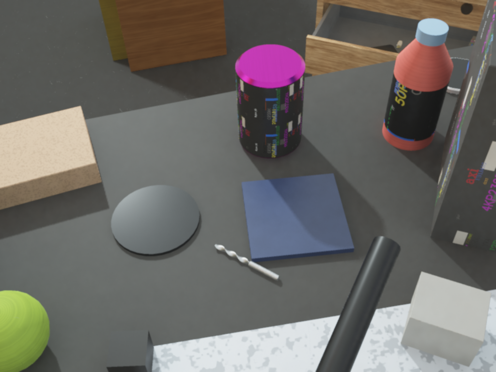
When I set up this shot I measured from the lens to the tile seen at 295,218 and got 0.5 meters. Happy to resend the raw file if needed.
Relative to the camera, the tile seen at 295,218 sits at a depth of 0.5 meters.
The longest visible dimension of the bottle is 0.12 meters.
